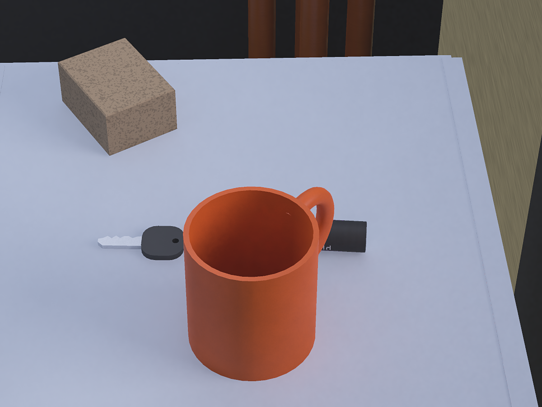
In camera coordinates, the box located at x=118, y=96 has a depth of 89.3 cm.
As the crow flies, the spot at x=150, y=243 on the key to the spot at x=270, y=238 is 8.8 cm.
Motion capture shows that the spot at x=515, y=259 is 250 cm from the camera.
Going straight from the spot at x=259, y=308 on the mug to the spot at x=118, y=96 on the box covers 22.6 cm.
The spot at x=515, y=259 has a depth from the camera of 250 cm.
